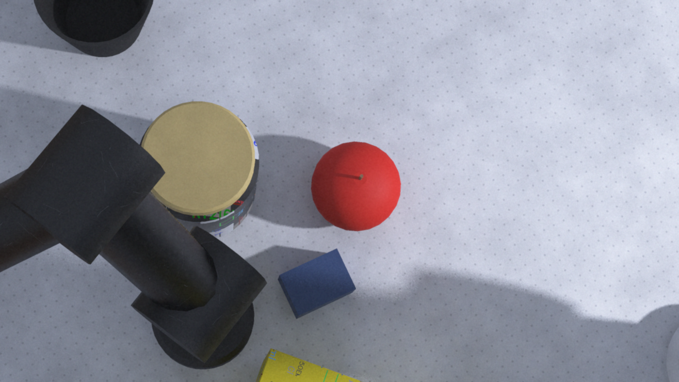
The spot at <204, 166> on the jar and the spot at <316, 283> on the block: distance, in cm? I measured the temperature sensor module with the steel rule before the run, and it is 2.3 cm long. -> about 14.2 cm
